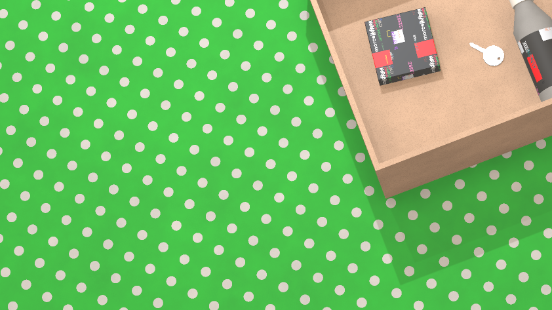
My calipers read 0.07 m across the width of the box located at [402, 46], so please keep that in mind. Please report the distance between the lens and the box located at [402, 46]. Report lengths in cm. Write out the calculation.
Actual size ~ 7.0 cm, as given
Endpoints: (371, 53), (433, 39)
Apparent size = sqrt((433 - 371)**2 + (53 - 39)**2) = 64 px
Focal length ~ 1690 px
Depth = focal length * actual size / apparent size = 1690 * 7.0 / 64 = 184.8 cm
